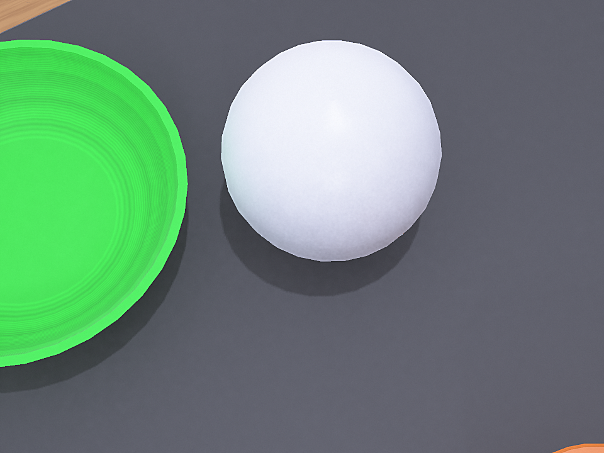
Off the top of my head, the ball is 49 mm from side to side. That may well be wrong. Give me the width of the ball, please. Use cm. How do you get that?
Depth: about 28.2 cm
Endpoints: (253, 228), (408, 73)
Apparent size = sqrt((408 - 253)^2 + (228 - 73)^2) = 219 px
Focal length: about 950 px
True size = depth * apparent size / focal length = 28.2 * 219 / 950 = 6.5 cm
